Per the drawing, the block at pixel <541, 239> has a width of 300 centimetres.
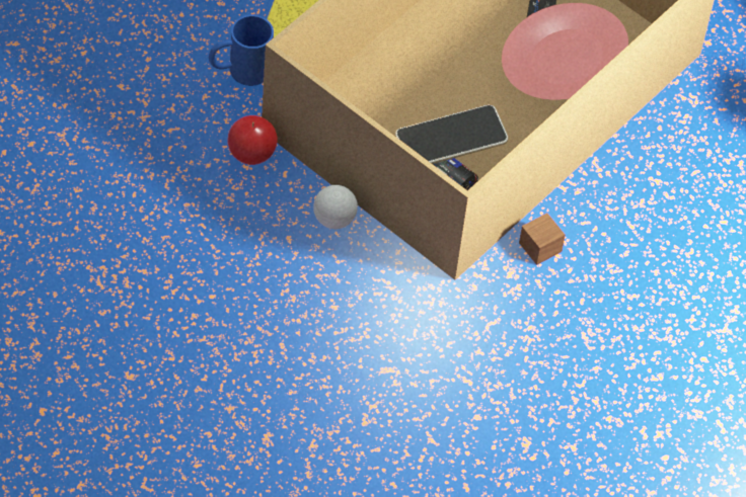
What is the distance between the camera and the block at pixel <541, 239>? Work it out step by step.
300 centimetres can't be right, so I'll go by the picture.
True size ~ 6.5 cm
Opposite edges: (523, 248), (561, 228)
Size in the image = sqrt((561 - 523)**2 + (248 - 228)**2) = 43 px
Focal length ~ 3070 px
Depth = focal length * true size / size in the image = 3070 * 6.5 / 43 = 464.1 cm
